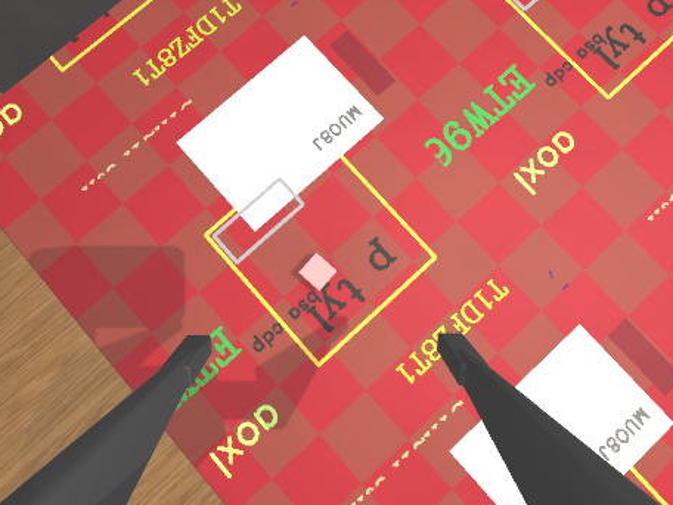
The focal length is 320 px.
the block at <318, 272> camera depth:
23 cm.
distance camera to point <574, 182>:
26 cm.
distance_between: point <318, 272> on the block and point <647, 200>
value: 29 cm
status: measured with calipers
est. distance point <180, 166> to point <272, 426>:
23 cm.
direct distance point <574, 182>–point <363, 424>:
27 cm.
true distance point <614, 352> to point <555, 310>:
6 cm.
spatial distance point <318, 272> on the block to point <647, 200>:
29 cm.
